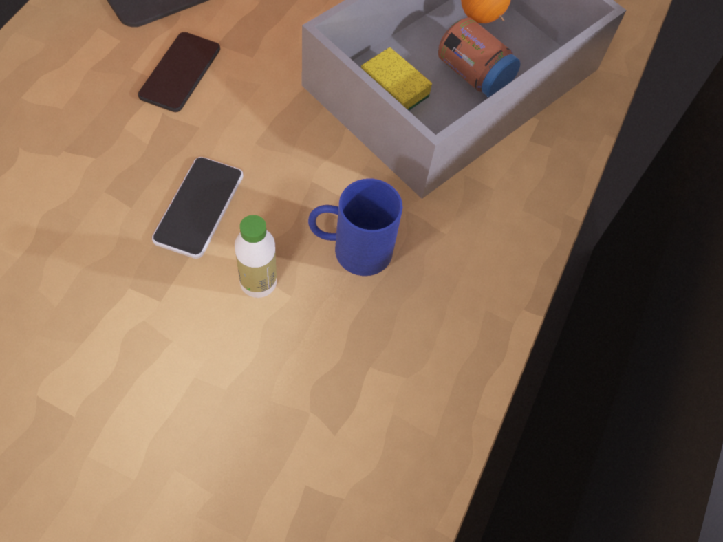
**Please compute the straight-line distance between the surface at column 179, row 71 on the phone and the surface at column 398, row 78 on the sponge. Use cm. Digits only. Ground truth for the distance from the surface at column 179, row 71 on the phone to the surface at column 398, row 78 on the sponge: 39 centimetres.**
39

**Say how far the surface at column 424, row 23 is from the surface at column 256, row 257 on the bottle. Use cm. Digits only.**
65.9

